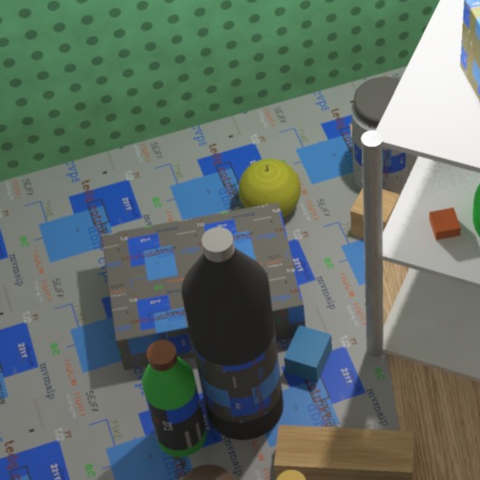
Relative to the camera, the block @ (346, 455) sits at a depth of 1.45 metres.
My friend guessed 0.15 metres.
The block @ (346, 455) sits 1.45 metres from the camera.
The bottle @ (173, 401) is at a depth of 1.4 metres.
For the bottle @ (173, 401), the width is 0.05 metres.
